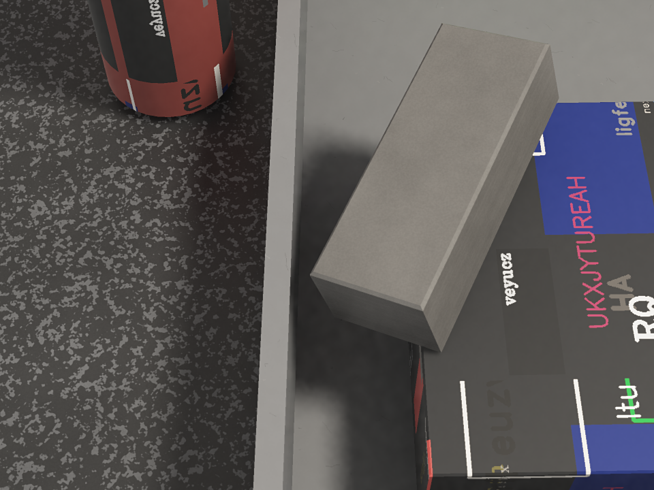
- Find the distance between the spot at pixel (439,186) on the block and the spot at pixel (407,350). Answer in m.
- roughly 0.1 metres
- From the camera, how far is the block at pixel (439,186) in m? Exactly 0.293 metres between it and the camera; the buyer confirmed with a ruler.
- That's 0.293 metres.
